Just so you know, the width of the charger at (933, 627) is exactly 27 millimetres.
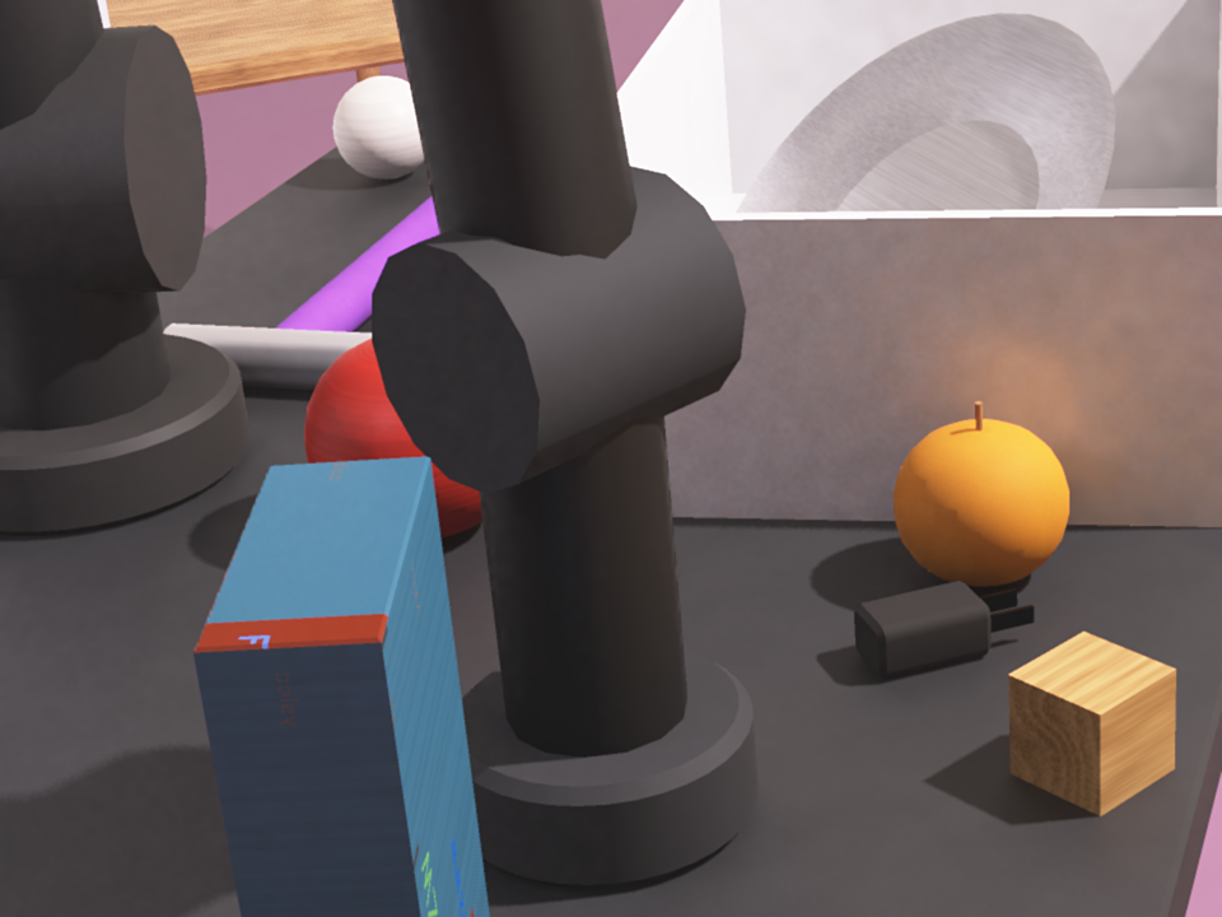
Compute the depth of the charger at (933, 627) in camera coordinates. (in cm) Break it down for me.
Physical span = 2.7 cm (your figure)
Endpoints: (935, 586), (953, 663)
Apparent span = sqrt((953 - 935)^2 + (663 - 586)^2) = 79 px
Focal length: about 2360 px
Distance from the camera = focal length * physical span / apparent span = 2360 * 2.7 / 79 = 80.7 cm
